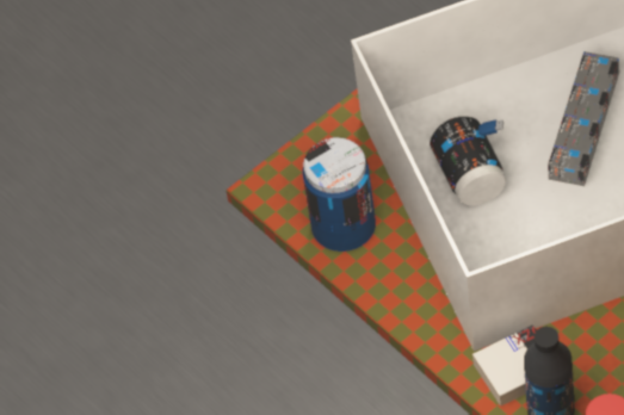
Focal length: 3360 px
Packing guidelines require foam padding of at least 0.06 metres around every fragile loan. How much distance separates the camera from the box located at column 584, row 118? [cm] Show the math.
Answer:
Physical size ≈ 5.2 cm
Edges: (565, 112), (602, 124)
Size in pixels = sqrt((602 - 565)^2 + (124 - 112)^2) = 39 px
Distance = focal length * physical size / size in pixels = 3360 * 5.2 / 39 = 448.0 cm
